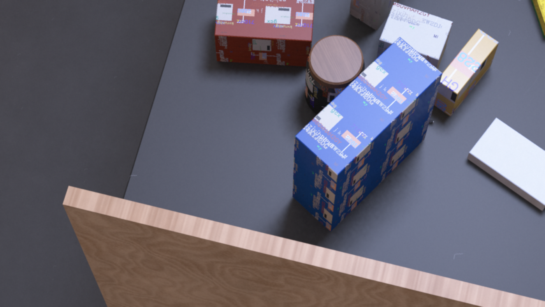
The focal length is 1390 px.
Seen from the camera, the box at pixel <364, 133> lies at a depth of 144 centimetres.
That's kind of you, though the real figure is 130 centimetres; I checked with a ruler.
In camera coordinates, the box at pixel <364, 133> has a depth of 130 centimetres.
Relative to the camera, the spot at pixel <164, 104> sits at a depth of 150 centimetres.
